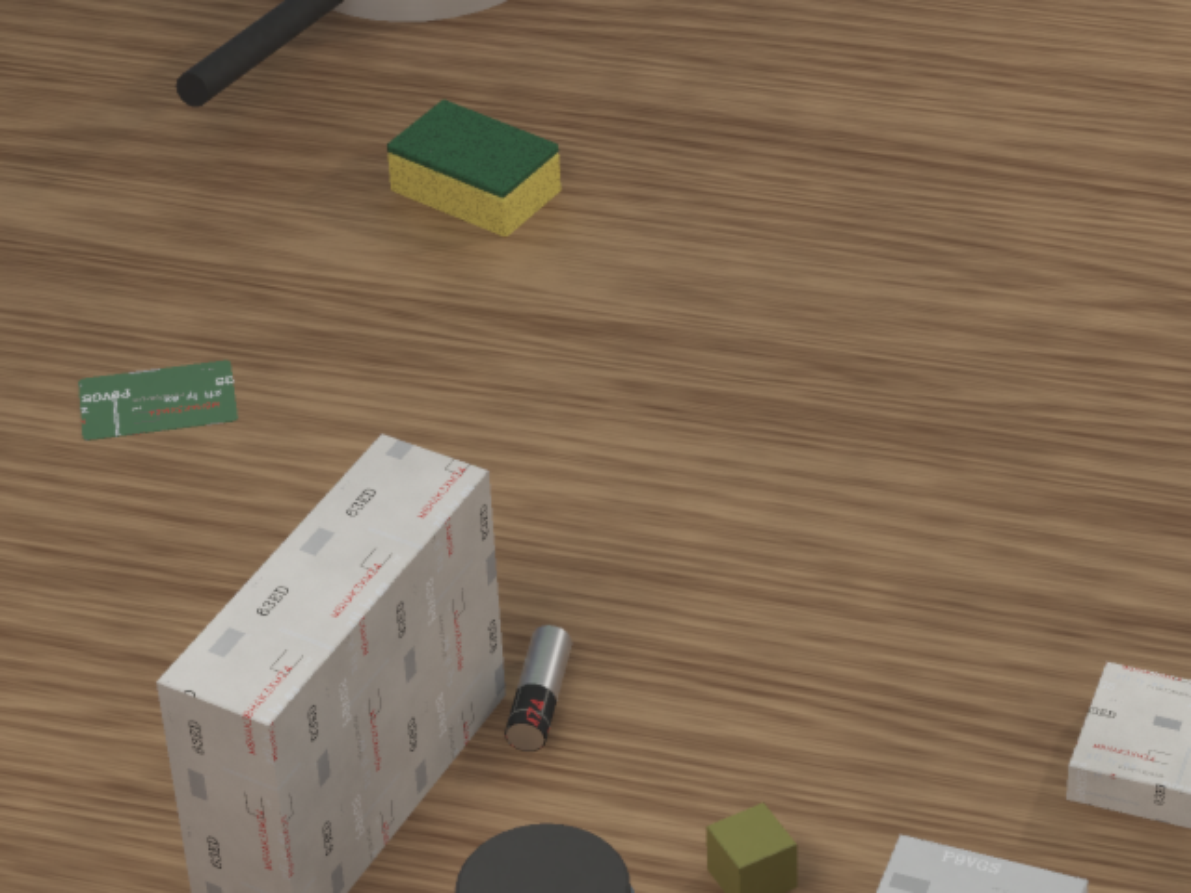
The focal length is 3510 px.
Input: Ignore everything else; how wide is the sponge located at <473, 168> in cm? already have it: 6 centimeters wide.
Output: 6
